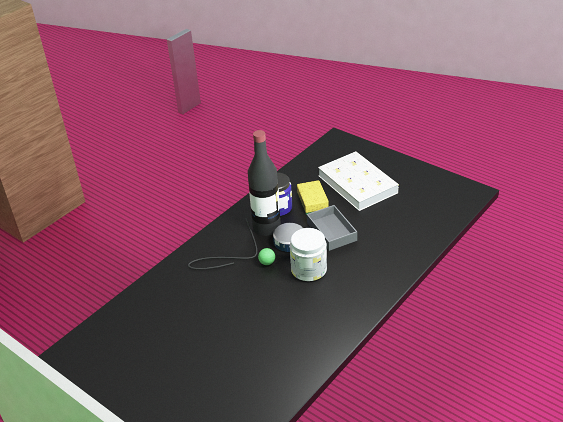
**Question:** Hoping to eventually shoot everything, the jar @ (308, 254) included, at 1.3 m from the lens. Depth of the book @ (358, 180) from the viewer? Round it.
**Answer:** The distance from the camera to the book @ (358, 180) is 2.1 m.

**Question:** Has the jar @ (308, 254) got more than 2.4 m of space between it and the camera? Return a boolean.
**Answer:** False

